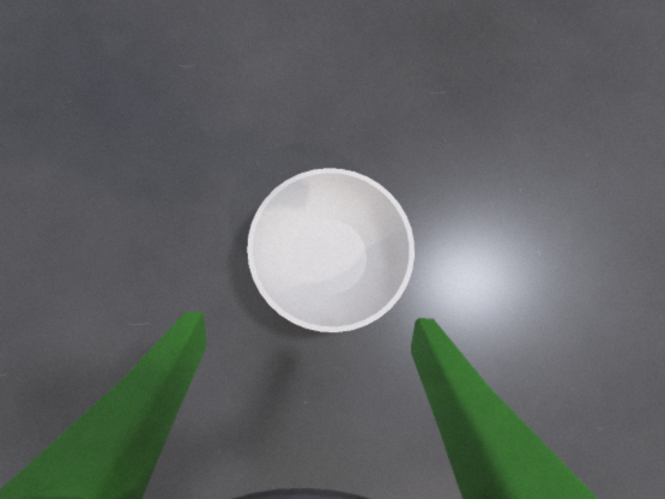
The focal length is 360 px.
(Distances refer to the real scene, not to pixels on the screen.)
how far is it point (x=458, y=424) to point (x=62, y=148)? 295mm
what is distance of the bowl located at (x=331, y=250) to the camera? 243mm
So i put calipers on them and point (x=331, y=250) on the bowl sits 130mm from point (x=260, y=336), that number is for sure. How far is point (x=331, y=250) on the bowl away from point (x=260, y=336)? 130mm
